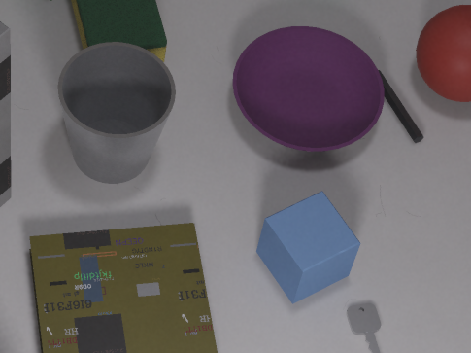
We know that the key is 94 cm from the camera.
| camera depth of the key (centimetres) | 94 |
